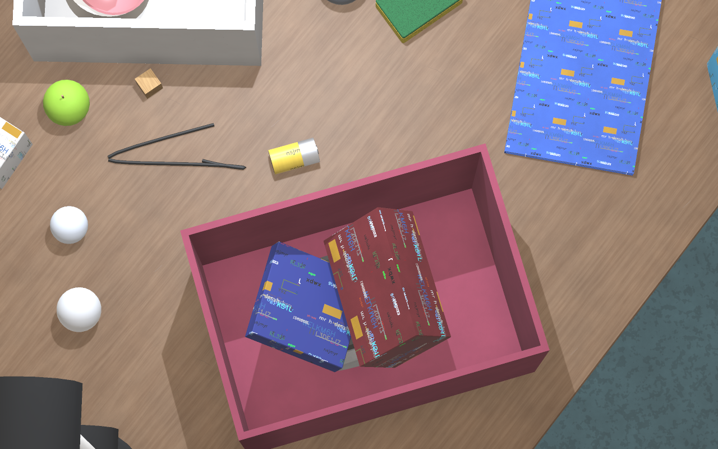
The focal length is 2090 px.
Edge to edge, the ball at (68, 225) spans 0.05 metres.
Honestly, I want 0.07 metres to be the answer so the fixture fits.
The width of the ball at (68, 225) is 0.05 metres.
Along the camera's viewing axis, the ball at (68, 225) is 2.66 metres out.
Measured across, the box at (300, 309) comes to 0.12 metres.
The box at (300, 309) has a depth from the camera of 2.55 metres.
